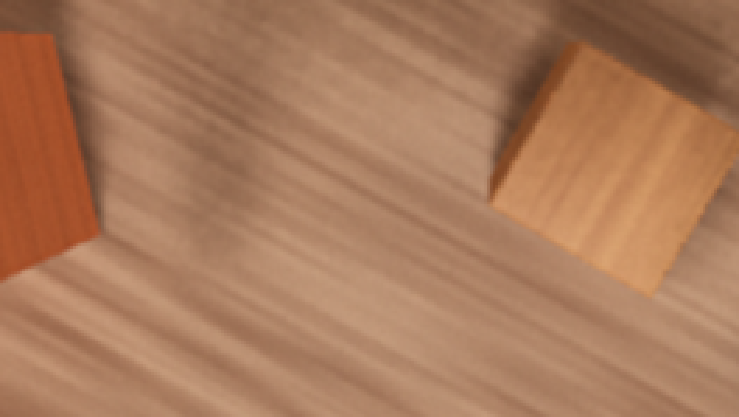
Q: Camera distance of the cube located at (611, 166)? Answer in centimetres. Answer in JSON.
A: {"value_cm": 14.4}
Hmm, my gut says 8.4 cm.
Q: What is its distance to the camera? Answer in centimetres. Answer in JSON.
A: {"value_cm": 14.4}
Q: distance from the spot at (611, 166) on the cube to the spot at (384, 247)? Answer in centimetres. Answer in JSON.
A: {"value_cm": 5.5}
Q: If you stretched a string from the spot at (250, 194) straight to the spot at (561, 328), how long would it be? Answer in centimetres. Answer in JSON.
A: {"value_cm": 6.7}
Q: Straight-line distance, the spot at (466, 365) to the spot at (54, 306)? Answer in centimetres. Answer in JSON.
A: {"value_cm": 8.4}
